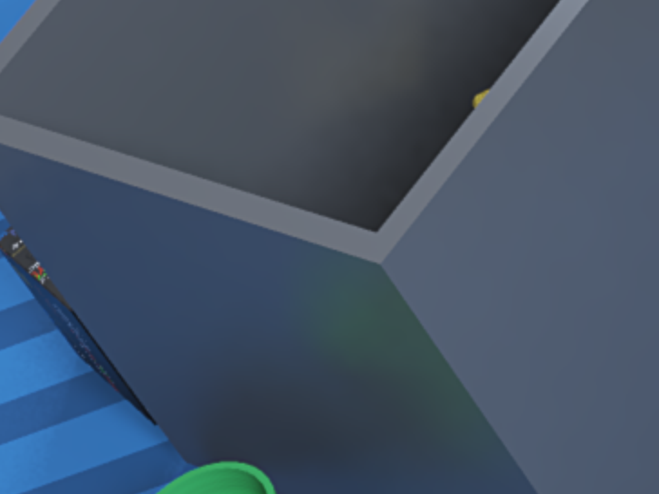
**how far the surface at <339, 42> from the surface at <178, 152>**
~0.1m.

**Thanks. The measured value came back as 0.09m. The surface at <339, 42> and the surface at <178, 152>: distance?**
0.09m.

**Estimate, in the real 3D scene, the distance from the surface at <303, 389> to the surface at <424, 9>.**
~0.23m.

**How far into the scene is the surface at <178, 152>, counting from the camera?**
~2.48m.

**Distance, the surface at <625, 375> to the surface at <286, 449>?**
~0.17m.

